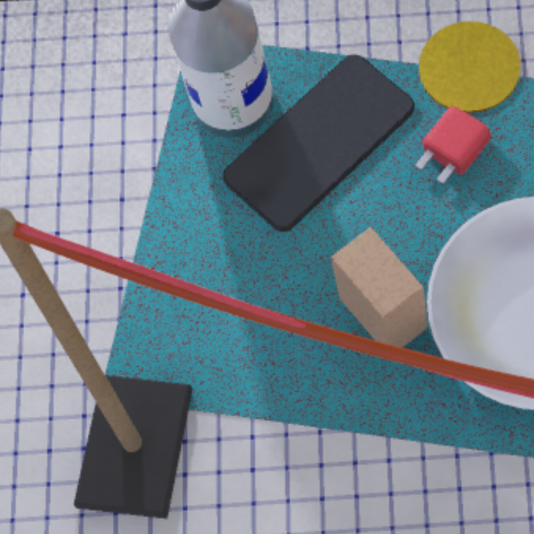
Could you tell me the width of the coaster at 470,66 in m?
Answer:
0.09 metres
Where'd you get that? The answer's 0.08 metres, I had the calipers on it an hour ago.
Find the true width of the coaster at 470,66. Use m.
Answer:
0.08 metres
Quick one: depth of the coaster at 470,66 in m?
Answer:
1.5 metres
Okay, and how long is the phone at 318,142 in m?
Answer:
0.15 metres
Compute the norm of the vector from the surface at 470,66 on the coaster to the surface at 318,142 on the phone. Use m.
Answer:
0.14 metres
